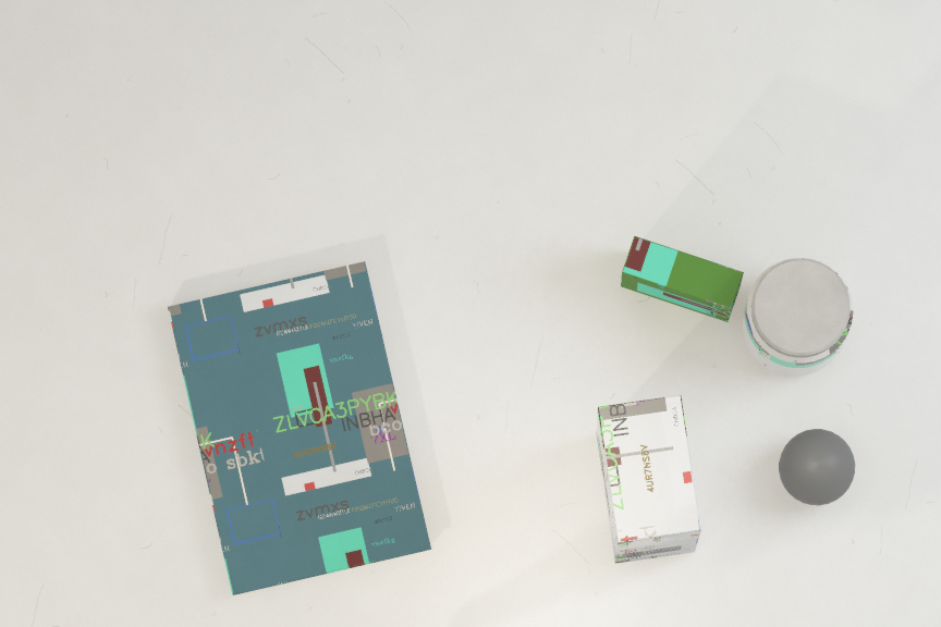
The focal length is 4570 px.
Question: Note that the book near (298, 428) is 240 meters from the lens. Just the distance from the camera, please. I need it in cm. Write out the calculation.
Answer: 240 meters can't be right, so I'll go by the picture.
Physical span ≈ 15.1 cm
Opposite edges: (200, 451), (397, 405)
Span in pixels = sqrt((397 - 200)^2 + (451 - 405)^2) = 202 px
Depth = focal length * physical span / span in pixels = 4570 * 15.1 / 202 = 341.6 cm
